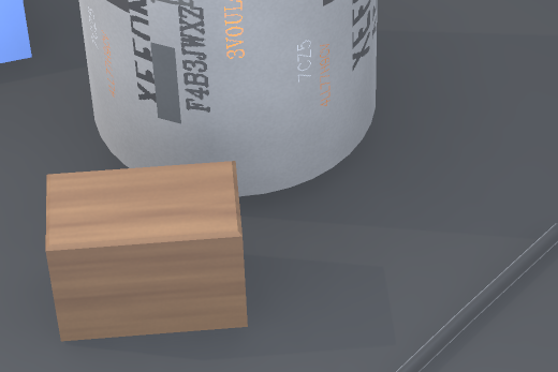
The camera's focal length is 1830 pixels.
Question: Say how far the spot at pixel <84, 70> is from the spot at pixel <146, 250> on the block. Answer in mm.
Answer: 98 mm

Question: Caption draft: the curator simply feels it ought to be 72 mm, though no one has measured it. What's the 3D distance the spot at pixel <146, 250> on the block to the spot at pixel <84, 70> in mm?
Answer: 98 mm

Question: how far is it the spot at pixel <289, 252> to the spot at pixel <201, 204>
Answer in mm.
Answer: 39 mm

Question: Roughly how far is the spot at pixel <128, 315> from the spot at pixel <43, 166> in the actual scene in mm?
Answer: 61 mm

